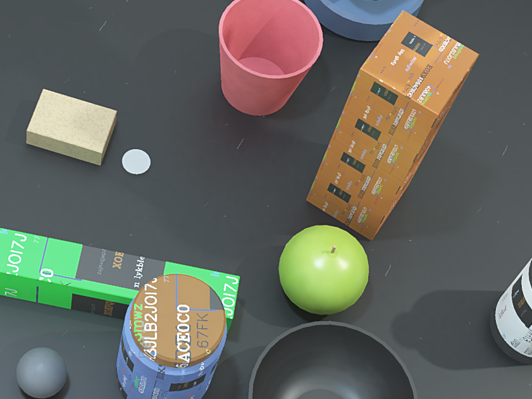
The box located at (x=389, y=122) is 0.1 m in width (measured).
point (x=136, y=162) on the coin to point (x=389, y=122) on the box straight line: 0.34 m
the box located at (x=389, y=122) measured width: 0.1 m
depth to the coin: 1.62 m
